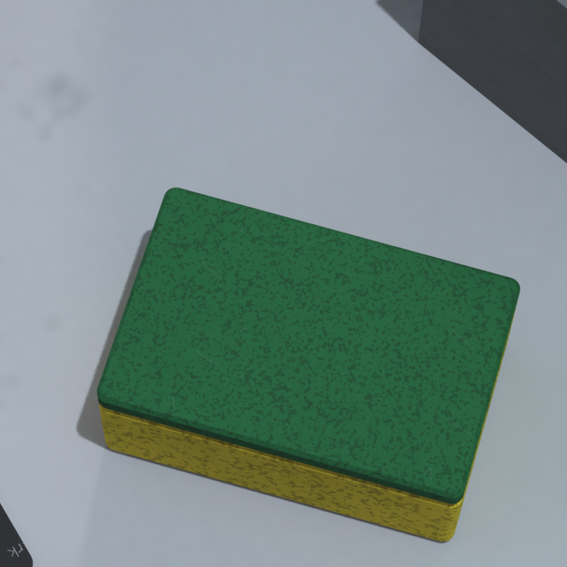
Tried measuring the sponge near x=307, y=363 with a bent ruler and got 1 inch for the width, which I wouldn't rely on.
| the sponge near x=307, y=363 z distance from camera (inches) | 22.7 |
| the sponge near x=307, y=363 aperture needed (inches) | 3.5 |
